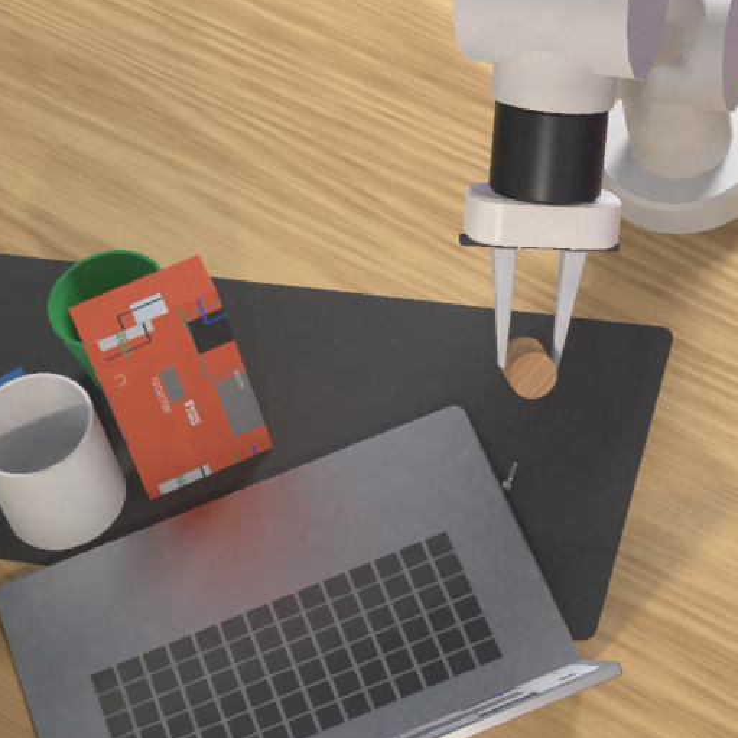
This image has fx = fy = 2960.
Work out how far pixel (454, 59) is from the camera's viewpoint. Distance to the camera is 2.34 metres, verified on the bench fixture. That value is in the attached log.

2.34 metres

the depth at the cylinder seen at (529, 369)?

~1.87 metres

